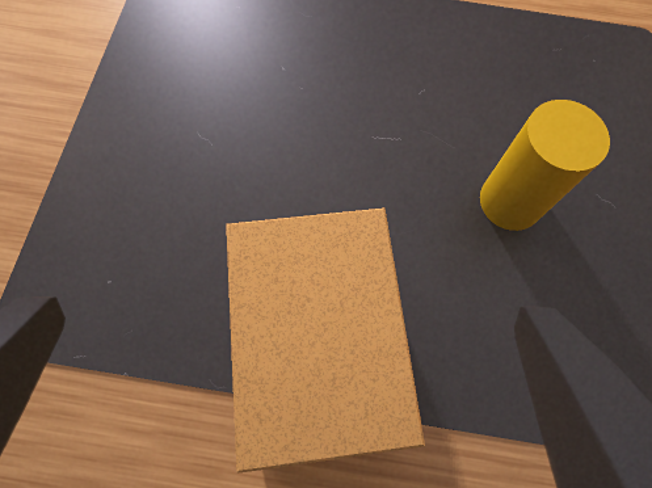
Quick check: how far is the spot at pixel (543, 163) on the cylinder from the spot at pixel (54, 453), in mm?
about 238 mm
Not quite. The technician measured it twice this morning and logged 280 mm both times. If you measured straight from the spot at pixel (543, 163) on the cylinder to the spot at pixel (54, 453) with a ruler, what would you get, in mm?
280 mm
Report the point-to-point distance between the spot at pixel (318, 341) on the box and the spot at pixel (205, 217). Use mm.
about 128 mm
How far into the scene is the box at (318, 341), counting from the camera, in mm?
about 203 mm
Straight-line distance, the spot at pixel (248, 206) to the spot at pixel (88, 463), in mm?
about 158 mm
